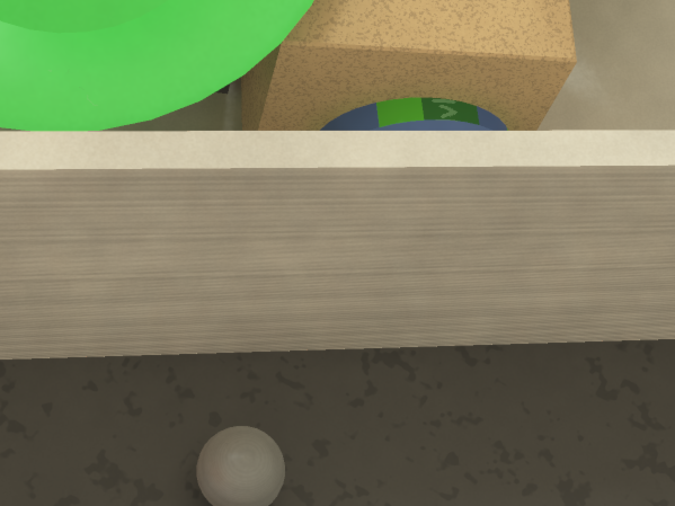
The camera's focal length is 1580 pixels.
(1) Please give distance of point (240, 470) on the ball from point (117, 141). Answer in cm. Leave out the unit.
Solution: 11.4
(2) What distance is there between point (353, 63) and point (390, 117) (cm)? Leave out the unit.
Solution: 2.4
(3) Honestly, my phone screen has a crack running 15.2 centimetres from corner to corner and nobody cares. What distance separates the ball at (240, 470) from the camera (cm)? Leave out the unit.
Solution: 43.8
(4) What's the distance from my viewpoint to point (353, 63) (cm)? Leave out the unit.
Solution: 43.5
